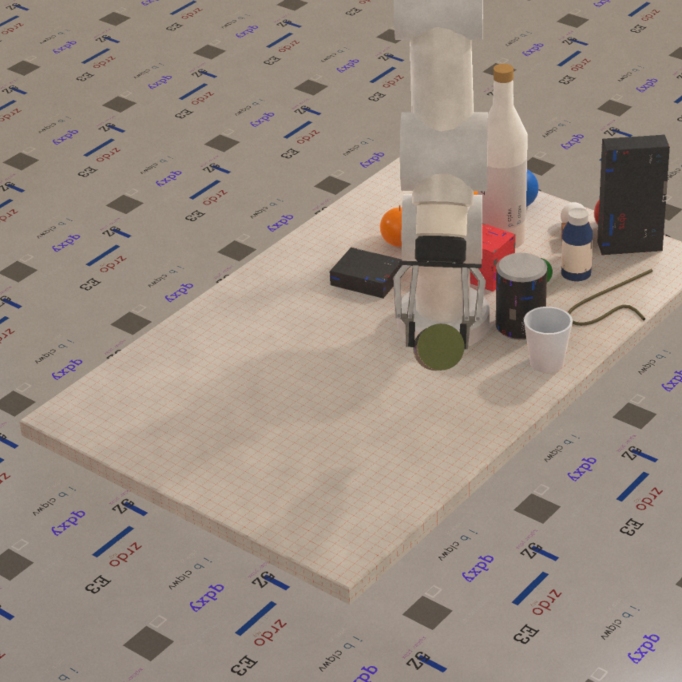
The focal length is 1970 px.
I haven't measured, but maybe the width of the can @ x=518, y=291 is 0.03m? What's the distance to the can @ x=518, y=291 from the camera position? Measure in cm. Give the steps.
Physical span ≈ 7.2 cm
Endpoints: (496, 296), (545, 296)
Span in the image = 545 - 496 = 49 px
Depth = focal length * physical span / span in the image = 1970 * 7.2 / 49 = 289.5 cm
